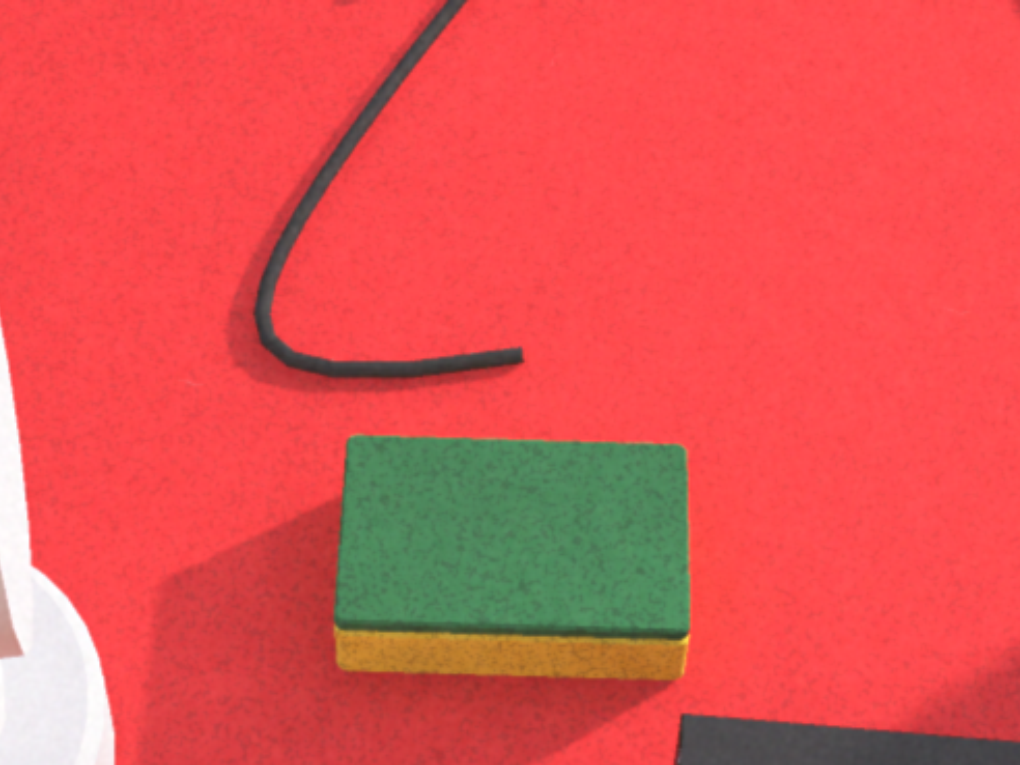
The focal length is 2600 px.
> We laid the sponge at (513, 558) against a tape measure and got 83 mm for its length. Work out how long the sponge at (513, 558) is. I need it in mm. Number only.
83
